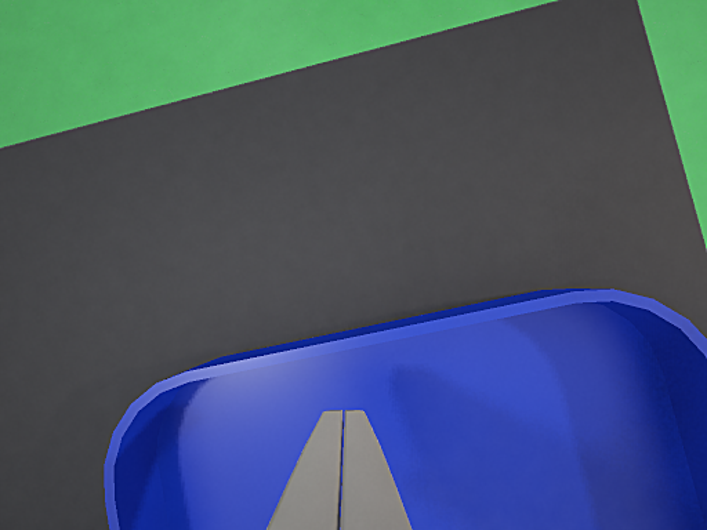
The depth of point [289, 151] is 7.6 inches.
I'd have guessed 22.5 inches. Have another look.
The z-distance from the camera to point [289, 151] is 7.6 inches.
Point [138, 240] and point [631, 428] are 10.1 inches apart.
